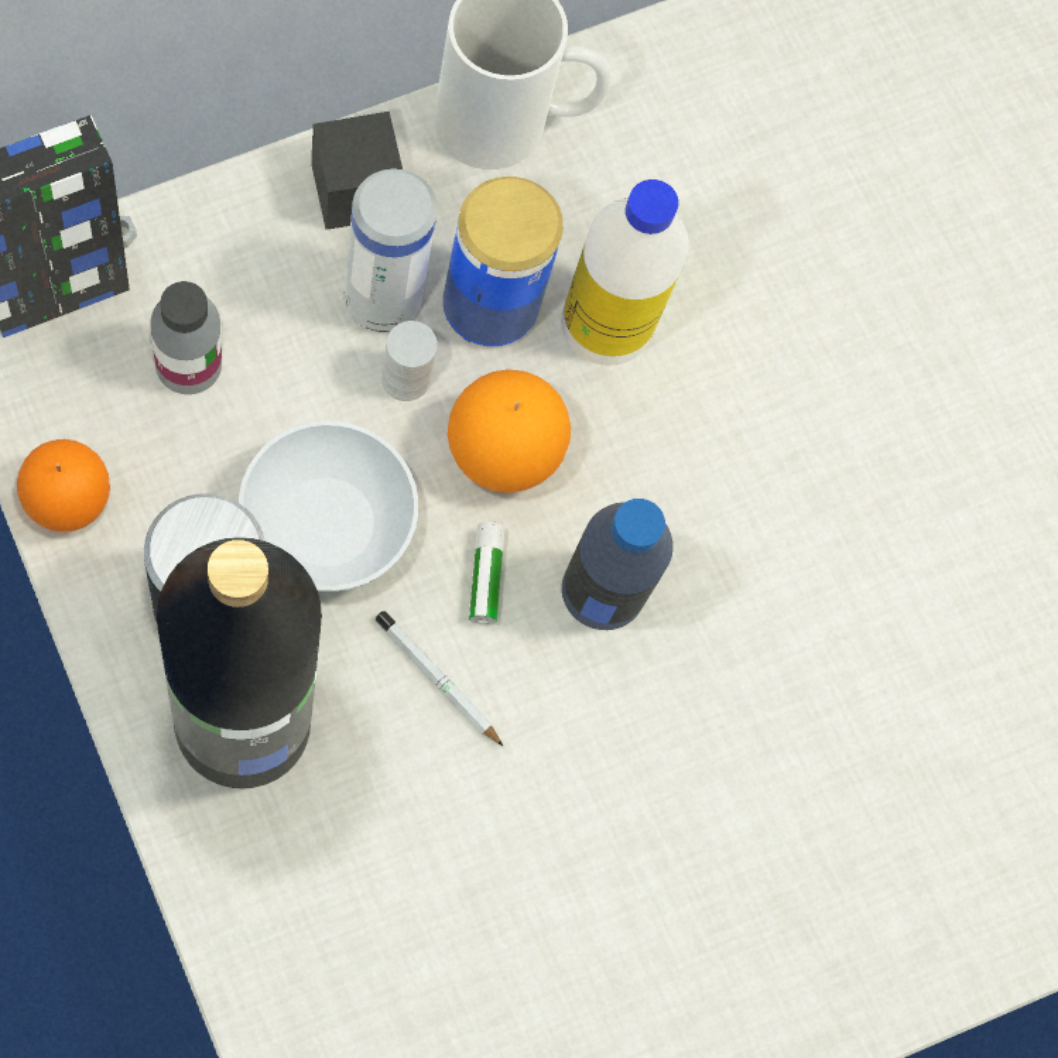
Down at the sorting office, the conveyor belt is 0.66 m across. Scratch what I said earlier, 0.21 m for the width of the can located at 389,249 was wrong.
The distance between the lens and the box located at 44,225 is 1.25 m.
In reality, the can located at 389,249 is 0.05 m wide.
